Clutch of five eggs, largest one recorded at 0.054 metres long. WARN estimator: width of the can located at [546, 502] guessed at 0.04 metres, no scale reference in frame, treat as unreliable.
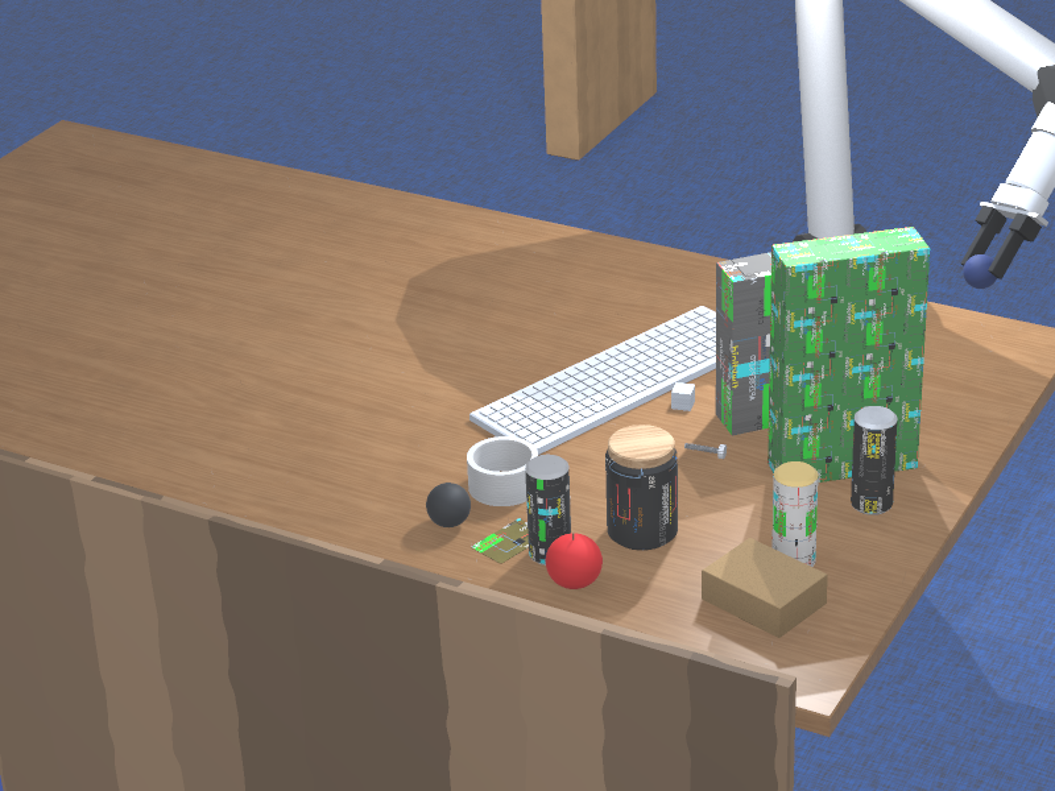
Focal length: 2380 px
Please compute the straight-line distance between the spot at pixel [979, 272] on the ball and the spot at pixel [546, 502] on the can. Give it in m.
The distance is about 0.6 metres.

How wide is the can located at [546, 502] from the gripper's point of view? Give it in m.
It measures about 0.05 metres.

